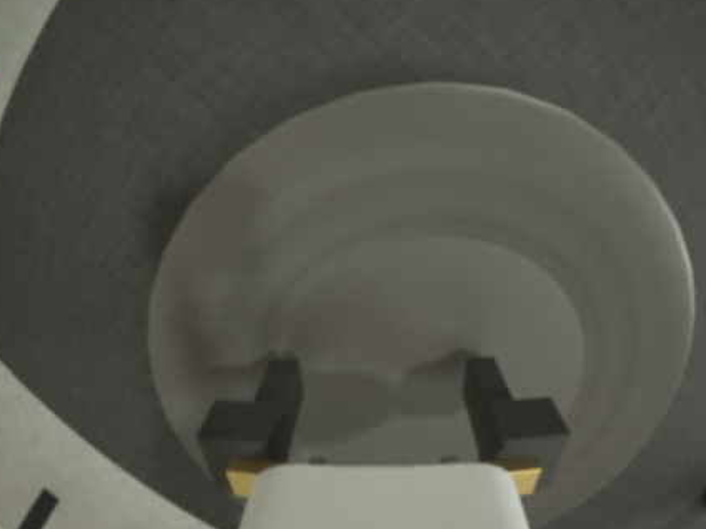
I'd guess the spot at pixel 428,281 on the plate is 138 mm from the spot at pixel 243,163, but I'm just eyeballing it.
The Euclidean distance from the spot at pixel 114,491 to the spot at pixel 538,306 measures 1864 mm.
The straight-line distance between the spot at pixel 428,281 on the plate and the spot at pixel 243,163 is 76 mm.
